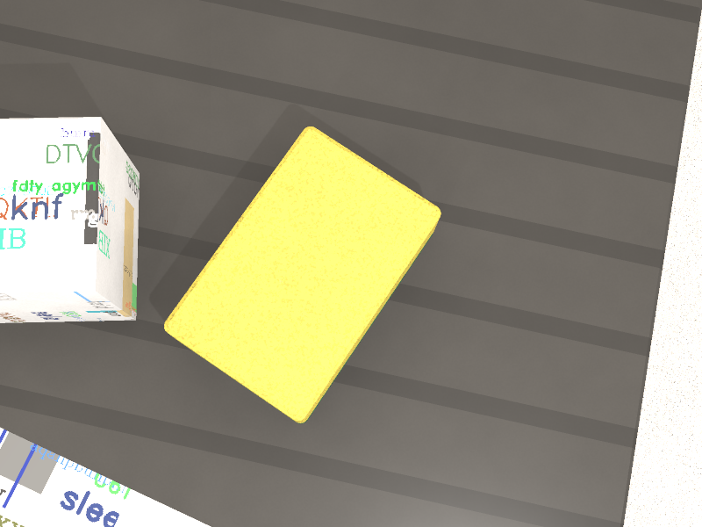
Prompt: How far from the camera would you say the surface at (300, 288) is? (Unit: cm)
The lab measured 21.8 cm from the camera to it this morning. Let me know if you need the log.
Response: 21.8 cm.

